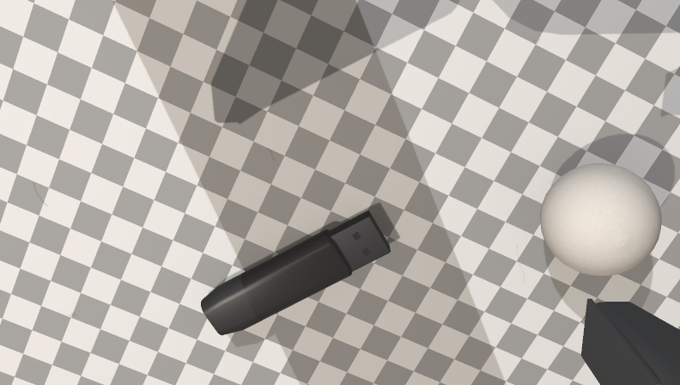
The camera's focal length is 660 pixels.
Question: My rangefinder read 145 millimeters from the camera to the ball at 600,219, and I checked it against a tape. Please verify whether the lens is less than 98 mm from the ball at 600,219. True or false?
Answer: false

